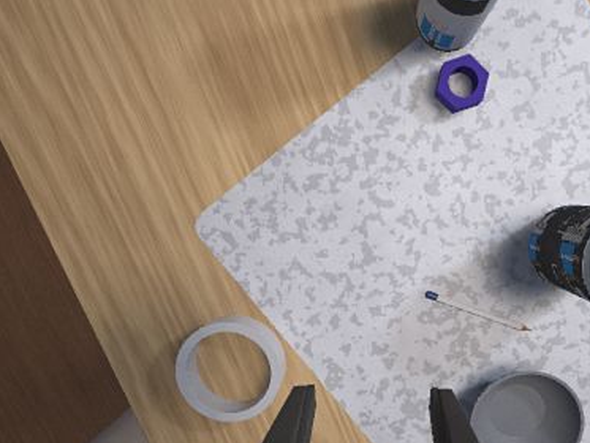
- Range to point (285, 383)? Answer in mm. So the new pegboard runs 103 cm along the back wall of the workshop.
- 411 millimeters
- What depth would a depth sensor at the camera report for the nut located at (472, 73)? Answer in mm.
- 357 millimeters
